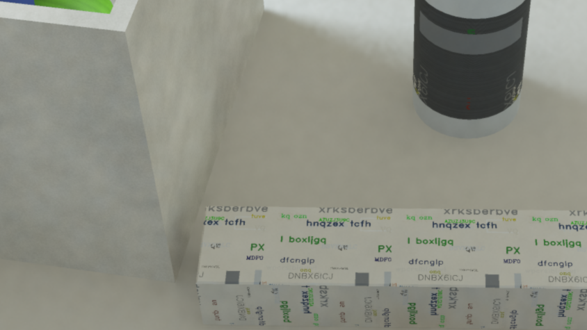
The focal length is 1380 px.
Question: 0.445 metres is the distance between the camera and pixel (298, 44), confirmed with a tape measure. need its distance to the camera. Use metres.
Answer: 0.445 metres

